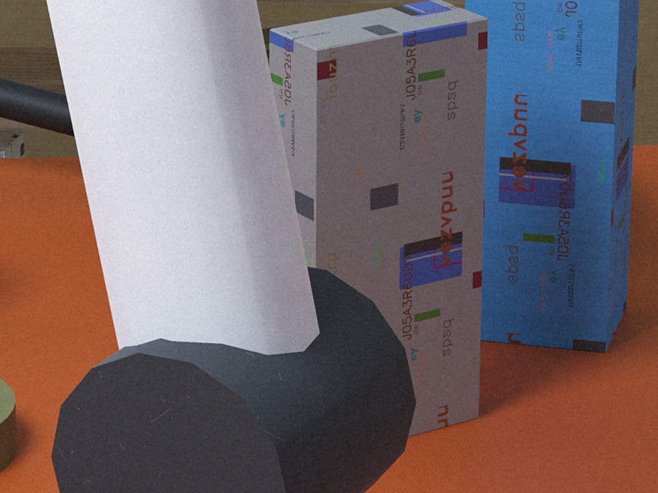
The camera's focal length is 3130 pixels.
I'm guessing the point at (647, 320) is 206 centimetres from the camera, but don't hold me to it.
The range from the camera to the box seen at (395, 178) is 141 centimetres.
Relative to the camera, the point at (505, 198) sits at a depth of 154 centimetres.
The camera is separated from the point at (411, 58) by 139 centimetres.
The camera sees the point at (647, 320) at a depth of 160 centimetres.
